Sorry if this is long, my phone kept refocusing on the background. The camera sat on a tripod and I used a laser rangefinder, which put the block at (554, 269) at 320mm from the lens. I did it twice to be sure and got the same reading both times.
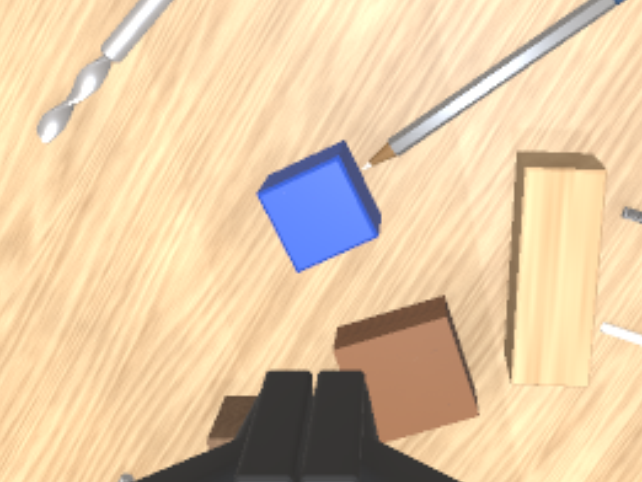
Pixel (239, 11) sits 334mm from the camera.
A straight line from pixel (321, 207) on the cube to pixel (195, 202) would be 56mm long.
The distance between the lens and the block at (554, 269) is 320mm.
